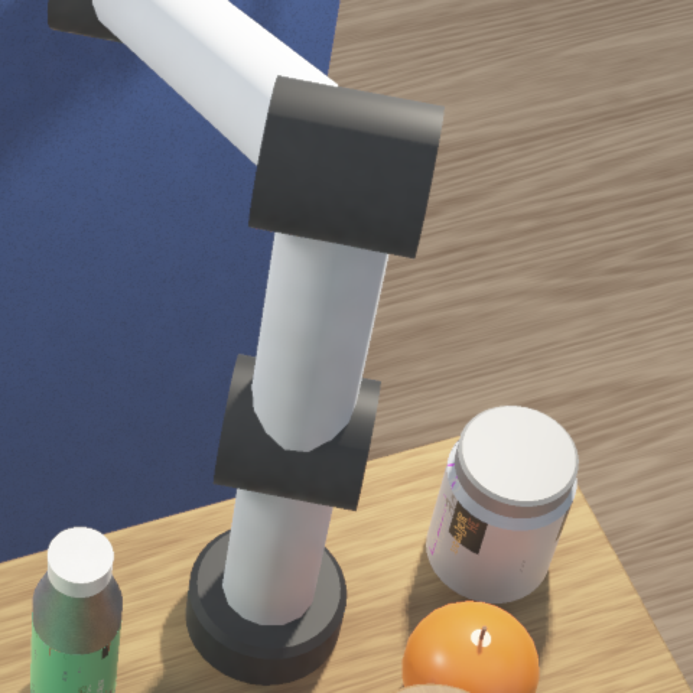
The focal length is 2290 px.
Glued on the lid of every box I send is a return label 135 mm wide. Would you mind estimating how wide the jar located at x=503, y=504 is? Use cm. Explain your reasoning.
Distance ≈ 116.3 cm
Endpoints: (443, 484), (563, 524)
Size in pixels = √((563 - 443)² + (524 - 484)²) = 126 px
Physical size = distance · size in pixels / focal length = 116.3 · 126 / 2290 = 6.4 cm
